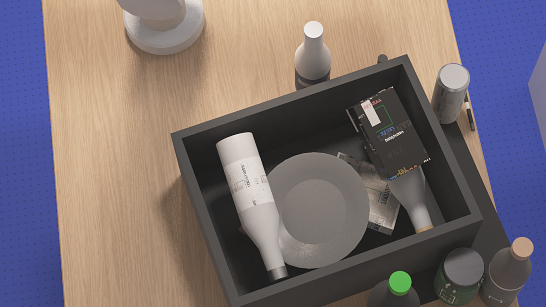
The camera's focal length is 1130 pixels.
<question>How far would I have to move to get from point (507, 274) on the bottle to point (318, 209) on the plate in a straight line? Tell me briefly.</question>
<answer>roughly 0.31 m</answer>
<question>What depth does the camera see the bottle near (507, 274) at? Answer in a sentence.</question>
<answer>It's about 1.68 m away.</answer>
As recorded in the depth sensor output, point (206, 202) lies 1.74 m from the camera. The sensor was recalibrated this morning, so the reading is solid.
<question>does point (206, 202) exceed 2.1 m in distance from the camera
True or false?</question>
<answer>False.</answer>
